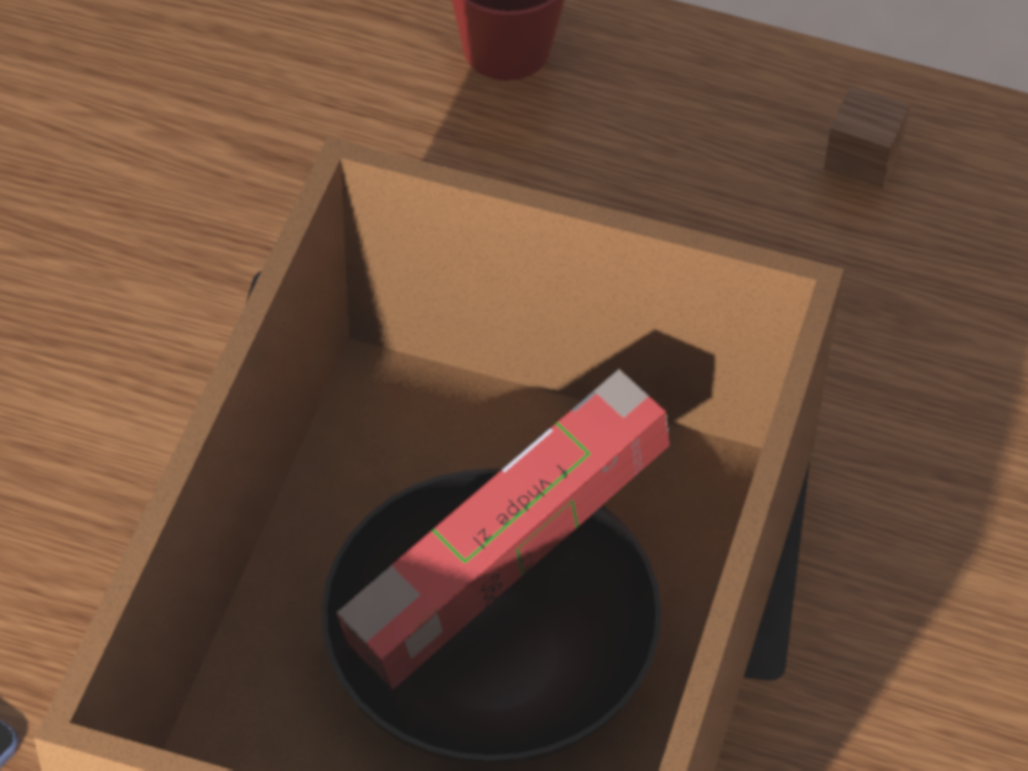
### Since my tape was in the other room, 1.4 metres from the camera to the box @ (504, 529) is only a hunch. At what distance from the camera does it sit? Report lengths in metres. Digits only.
1.5

